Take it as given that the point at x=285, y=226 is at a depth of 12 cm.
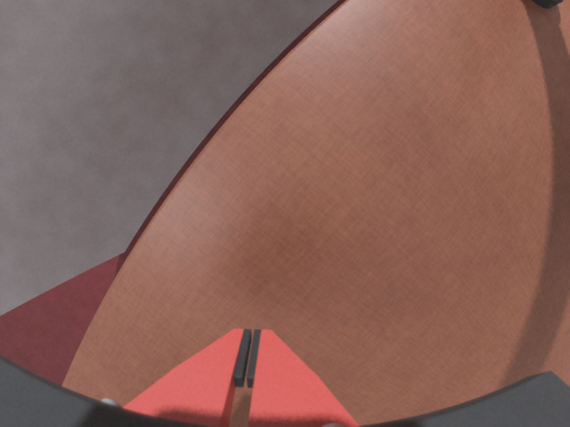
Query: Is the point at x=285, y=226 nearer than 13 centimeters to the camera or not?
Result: Yes.
